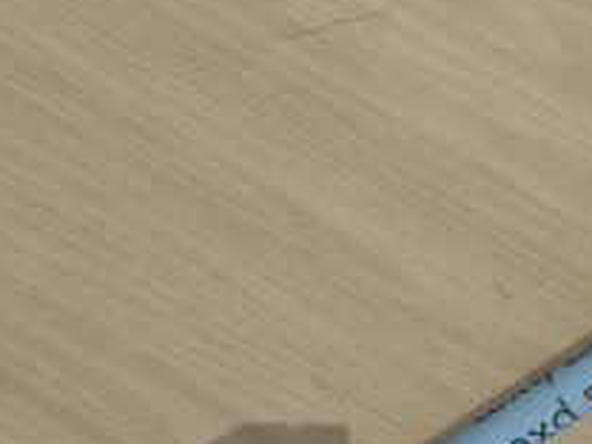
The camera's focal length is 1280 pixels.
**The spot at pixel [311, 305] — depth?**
Around 23.7 centimetres

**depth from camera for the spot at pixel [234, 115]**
Around 22.4 centimetres

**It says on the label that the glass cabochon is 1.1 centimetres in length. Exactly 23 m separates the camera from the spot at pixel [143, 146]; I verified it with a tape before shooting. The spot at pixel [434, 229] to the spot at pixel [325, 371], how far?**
Around 3.5 centimetres

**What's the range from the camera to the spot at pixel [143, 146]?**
23 m can't be right. It looks like about 22.8 centimetres.

